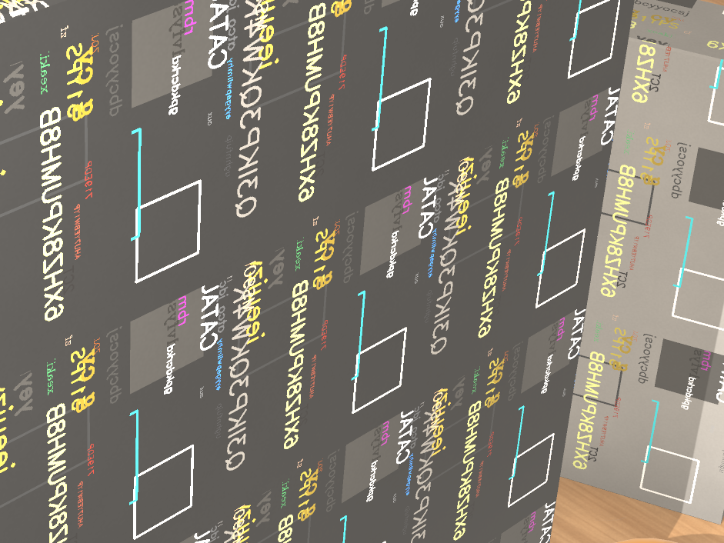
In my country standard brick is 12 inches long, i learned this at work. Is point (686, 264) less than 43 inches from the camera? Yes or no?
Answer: yes
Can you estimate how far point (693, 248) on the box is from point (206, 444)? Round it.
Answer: roughly 11 inches
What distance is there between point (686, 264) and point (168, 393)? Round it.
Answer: roughly 12 inches
